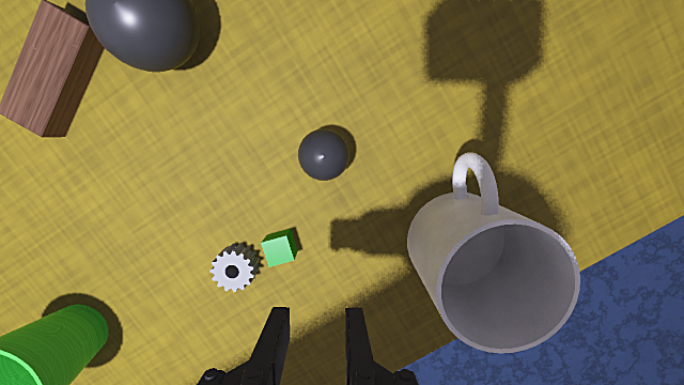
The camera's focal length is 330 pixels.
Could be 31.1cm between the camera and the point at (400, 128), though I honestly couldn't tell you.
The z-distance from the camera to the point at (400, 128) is 26.9cm.
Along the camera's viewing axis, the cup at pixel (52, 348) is 24.3cm out.
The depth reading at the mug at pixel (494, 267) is 28.4cm.
